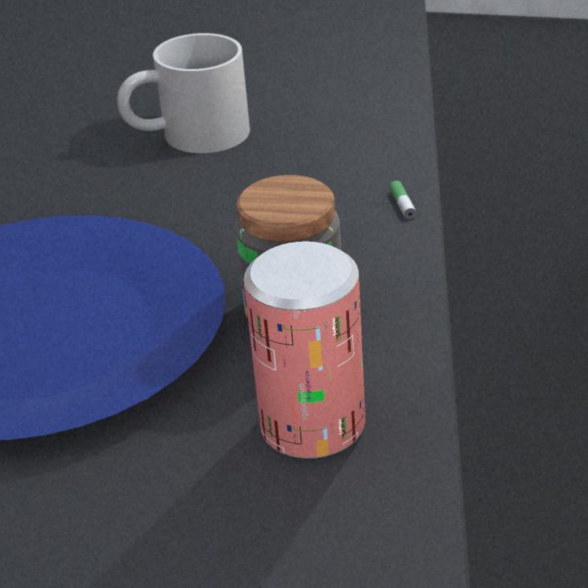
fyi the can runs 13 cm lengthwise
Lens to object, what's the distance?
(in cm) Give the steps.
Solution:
Physical size ≈ 13.0 cm (as stated)
Edge pixels: (299, 242), (309, 458)
Apparent size = √((309 − 299)² + (458 − 242)²) = 216 px
Focal length ≈ 1230 px
Depth = focal length × physical size ÷ apparent size = 1230 × 13.0 ÷ 216 = 74.0 cm
